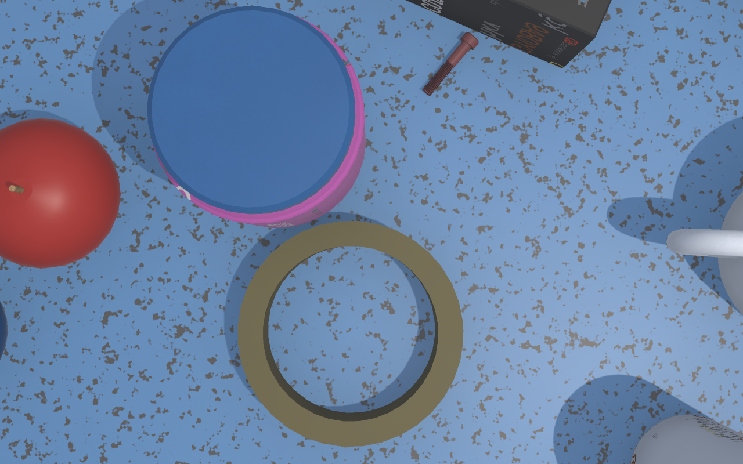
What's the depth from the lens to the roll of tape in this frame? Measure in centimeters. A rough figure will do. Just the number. 45
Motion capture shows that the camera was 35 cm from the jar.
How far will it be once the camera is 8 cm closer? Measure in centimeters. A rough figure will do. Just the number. 27
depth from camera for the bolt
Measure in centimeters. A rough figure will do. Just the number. 45
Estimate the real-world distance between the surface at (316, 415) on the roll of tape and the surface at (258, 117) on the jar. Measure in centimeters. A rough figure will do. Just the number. 14
